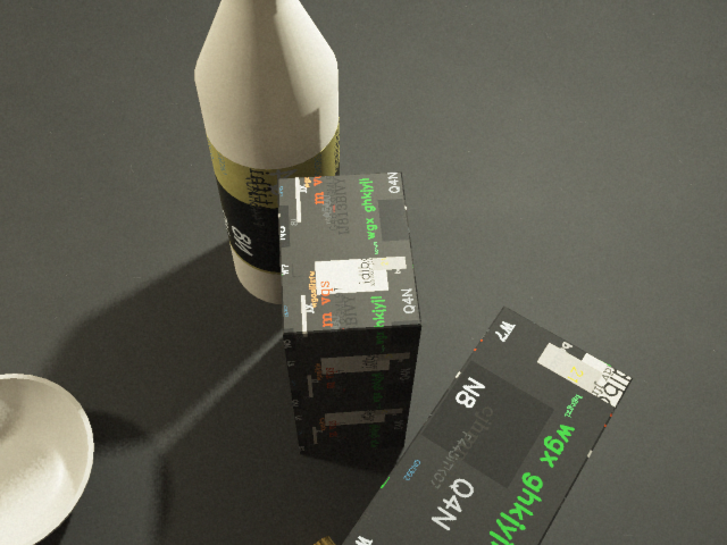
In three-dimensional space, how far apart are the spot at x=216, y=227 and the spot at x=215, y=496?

20 cm

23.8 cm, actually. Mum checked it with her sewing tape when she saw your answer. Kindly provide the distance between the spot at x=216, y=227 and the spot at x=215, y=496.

23.8 cm

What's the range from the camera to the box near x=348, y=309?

49.4 cm

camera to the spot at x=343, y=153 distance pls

80.3 cm

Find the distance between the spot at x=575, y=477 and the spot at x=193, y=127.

54.6 cm

